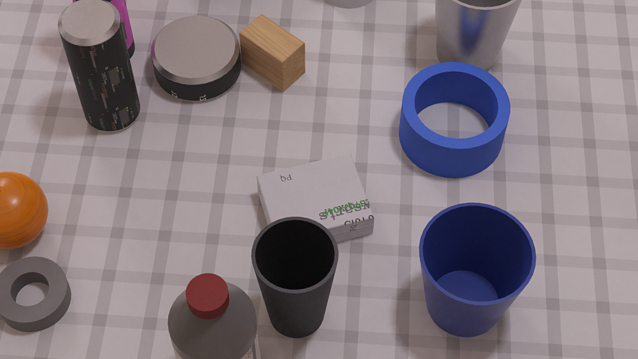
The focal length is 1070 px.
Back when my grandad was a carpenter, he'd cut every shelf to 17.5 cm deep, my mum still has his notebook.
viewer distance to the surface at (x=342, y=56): 105.8 cm
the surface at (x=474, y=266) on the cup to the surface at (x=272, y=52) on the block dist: 27.5 cm
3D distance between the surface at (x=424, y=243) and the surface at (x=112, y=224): 28.8 cm
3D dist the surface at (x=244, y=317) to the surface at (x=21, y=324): 22 cm
